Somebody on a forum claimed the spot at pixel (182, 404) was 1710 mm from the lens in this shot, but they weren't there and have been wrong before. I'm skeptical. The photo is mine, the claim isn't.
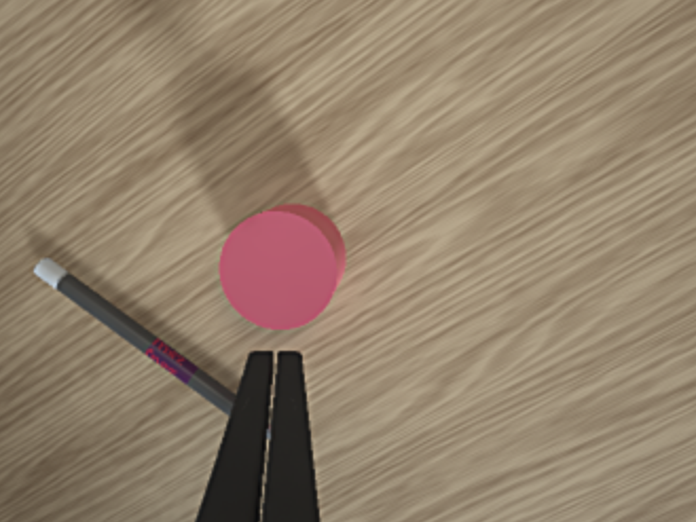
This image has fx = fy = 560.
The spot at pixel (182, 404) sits 211 mm from the camera.
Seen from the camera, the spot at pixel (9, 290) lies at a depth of 210 mm.
